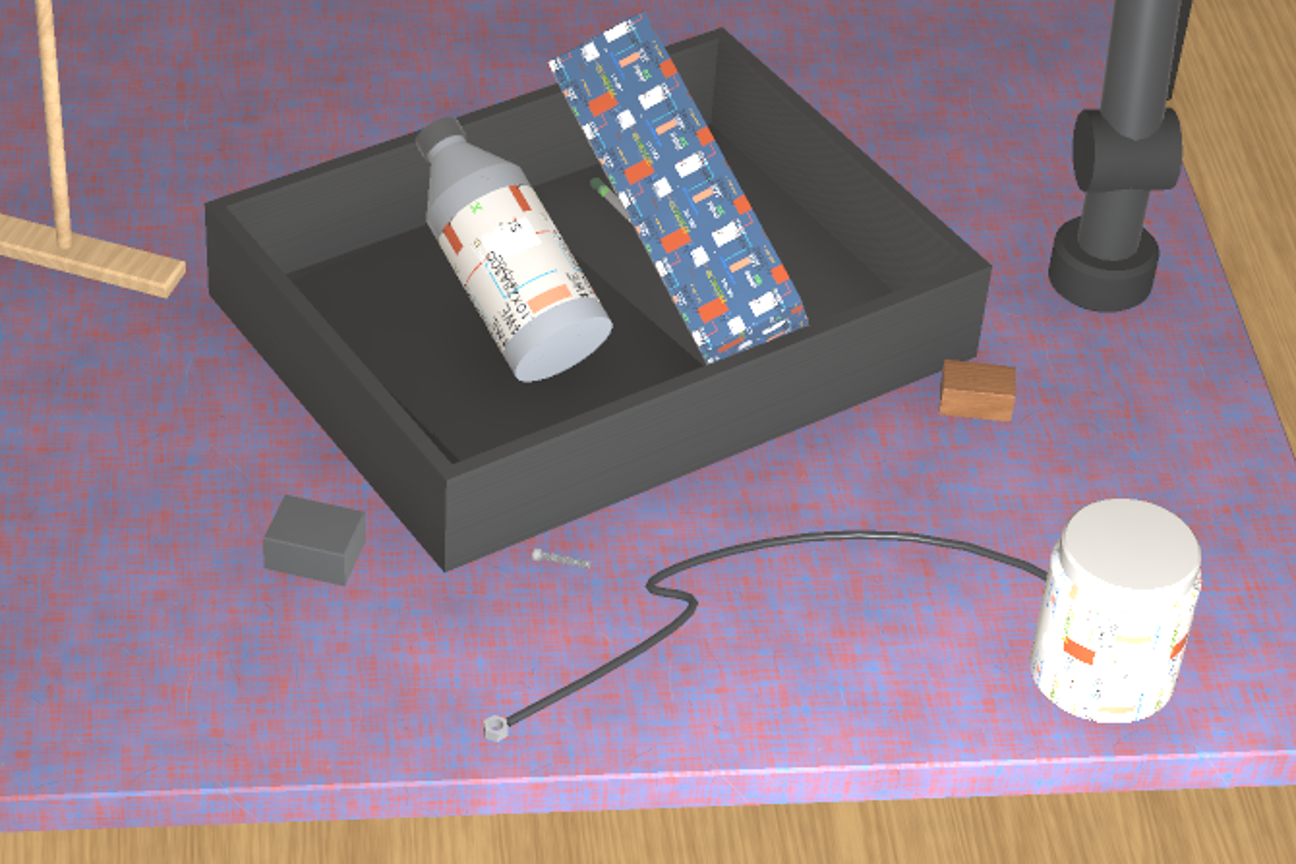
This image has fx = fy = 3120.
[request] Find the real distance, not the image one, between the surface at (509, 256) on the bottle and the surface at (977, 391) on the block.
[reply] roughly 0.31 metres
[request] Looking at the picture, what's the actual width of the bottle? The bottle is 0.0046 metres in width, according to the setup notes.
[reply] It looks closer to 0.07 metres, so I'd double-check that 0.0046 metres.
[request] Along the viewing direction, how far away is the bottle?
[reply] roughly 1.9 metres
